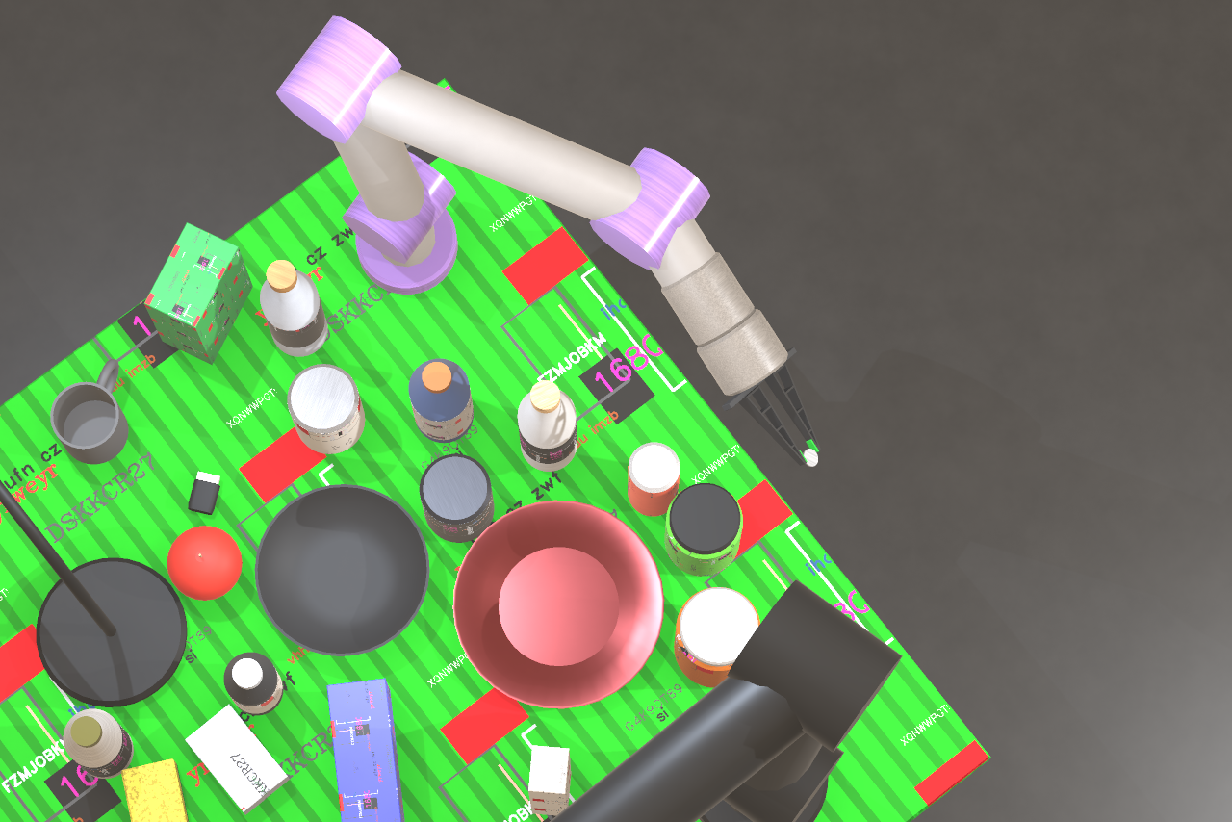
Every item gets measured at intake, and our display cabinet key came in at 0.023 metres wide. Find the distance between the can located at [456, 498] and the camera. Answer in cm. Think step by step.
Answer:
Real span: about 7.2 cm
Endpoints: (422, 505), (491, 491)
Span in the image = sqrt((491 - 422)^2 + (505 - 491)^2) = 70 px
Focal length: about 3720 px
Depth = focal length * real span / span in the image = 3720 * 7.2 / 70 = 382.6 cm
